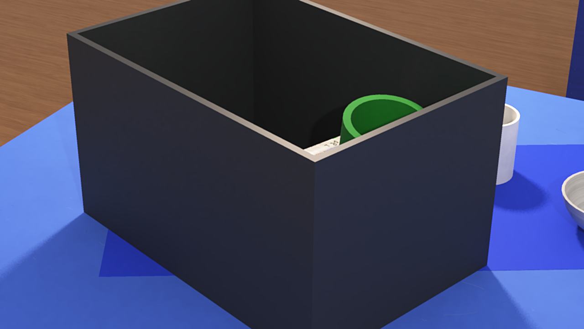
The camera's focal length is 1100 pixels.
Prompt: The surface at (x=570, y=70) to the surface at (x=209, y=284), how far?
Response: 1854 mm

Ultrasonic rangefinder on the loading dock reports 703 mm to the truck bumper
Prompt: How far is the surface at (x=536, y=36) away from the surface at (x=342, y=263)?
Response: 2973 mm

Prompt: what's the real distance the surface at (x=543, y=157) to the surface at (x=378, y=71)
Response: 312 mm

